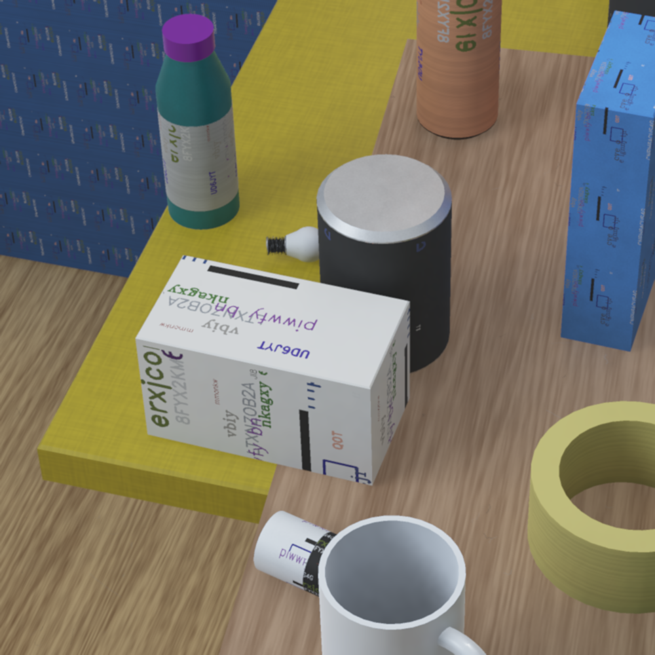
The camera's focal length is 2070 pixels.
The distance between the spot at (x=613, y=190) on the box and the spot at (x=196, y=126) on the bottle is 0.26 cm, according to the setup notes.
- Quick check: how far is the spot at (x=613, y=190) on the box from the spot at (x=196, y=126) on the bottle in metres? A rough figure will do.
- About 0.26 metres, going by the photo. Is 0.26 cm a typo?
